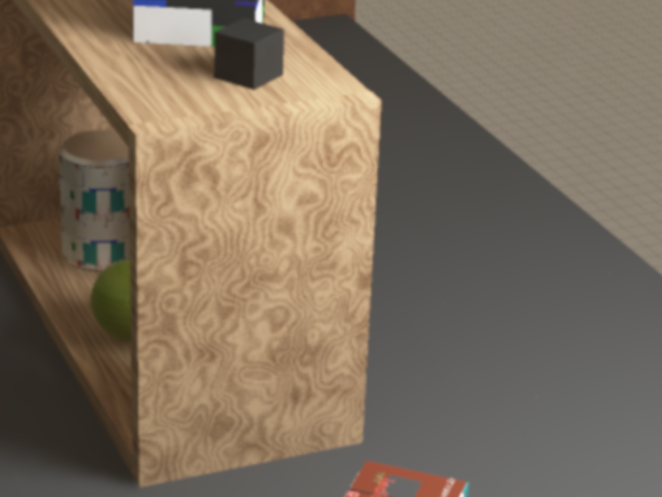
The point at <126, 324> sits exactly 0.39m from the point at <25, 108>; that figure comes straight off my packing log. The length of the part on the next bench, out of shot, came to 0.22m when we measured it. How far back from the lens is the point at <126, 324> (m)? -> about 2.25m
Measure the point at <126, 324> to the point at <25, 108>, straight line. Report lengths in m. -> 0.39m
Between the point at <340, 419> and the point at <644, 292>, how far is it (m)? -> about 0.55m
